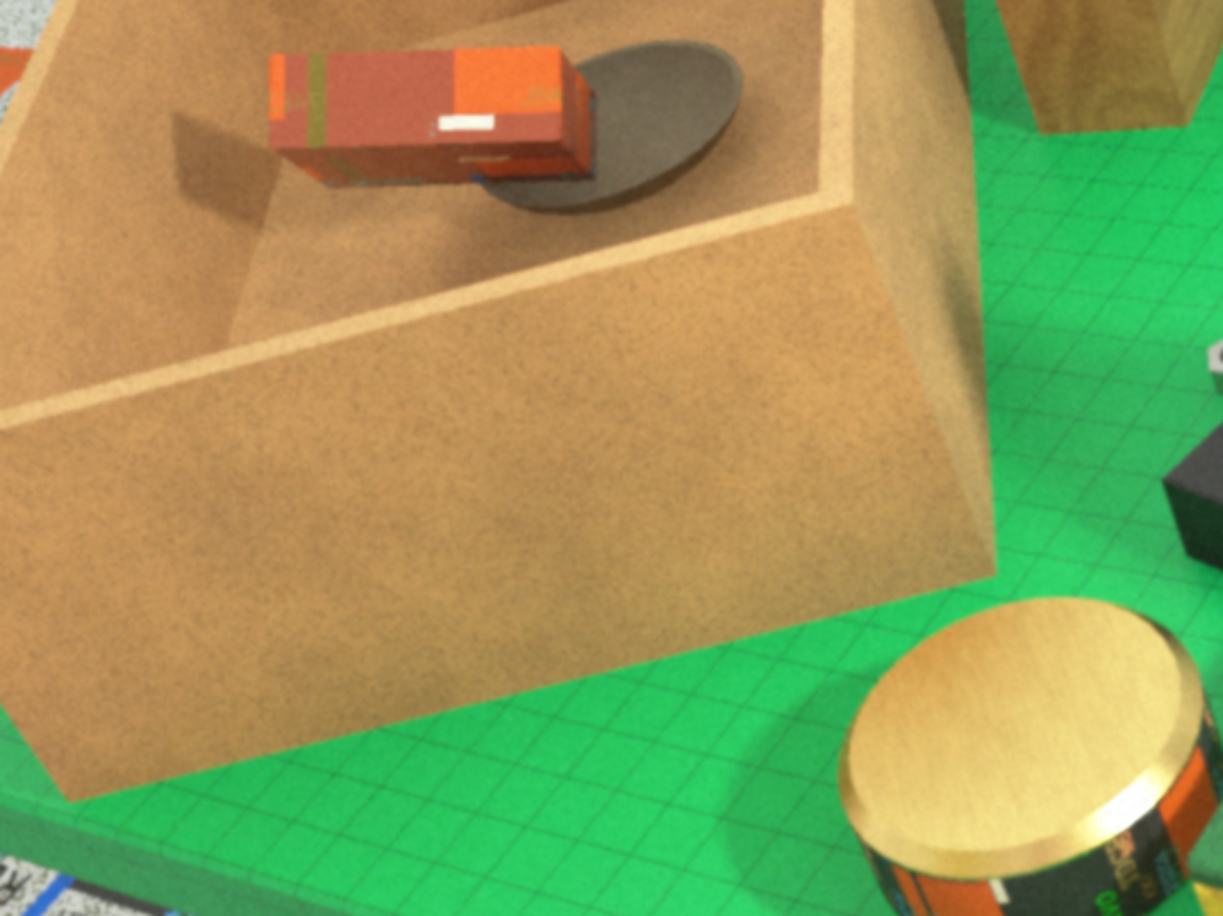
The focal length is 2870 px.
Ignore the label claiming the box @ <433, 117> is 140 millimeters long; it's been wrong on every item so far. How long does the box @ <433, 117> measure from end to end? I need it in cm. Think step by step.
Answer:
Depth ~ 88.1 cm
Endpoints: (268, 122), (593, 113)
Size in the image = sqrt((593 - 268)**2 + (122 - 113)**2) = 325 px
True size = depth * size in the image / focal length = 88.1 * 325 / 2870 = 10.0 cm
